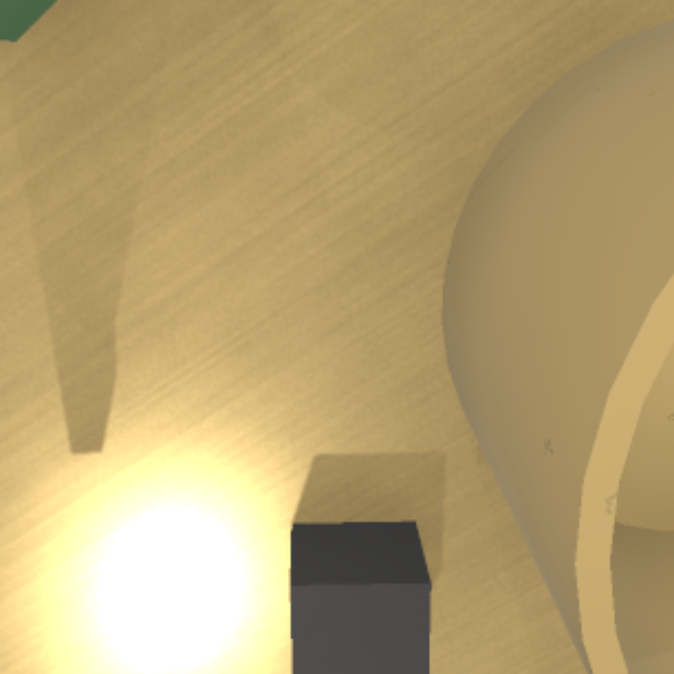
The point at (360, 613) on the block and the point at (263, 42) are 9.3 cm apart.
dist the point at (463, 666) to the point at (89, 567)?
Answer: 7.6 cm
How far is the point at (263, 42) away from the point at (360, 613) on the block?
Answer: It's 9.3 cm, as stated.
